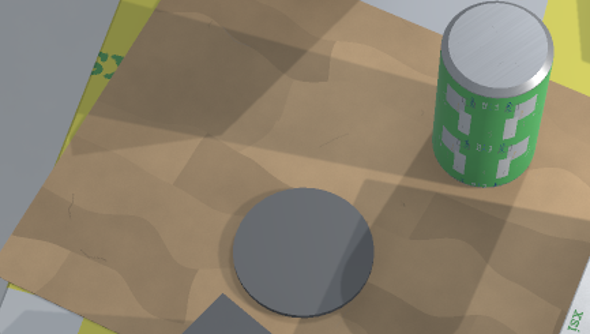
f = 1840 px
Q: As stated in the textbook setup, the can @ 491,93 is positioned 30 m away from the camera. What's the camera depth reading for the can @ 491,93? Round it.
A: 30 m can't be right. It looks like about 1.06 m.
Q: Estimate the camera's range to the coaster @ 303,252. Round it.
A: 1.14 m
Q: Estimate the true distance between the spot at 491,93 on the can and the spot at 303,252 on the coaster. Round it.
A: 0.17 m
